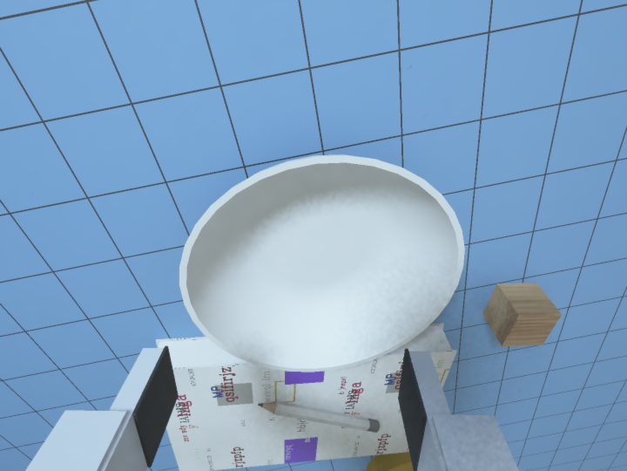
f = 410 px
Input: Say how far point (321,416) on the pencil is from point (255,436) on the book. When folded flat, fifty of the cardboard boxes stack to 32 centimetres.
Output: 5.4 centimetres.
